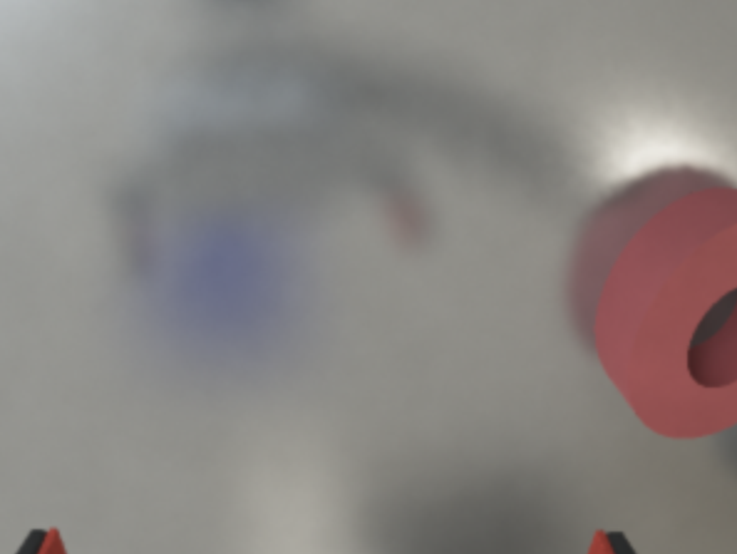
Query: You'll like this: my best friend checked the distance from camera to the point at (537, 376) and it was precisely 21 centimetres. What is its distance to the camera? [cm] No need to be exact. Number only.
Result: 21
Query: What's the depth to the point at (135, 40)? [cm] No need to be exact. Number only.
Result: 14
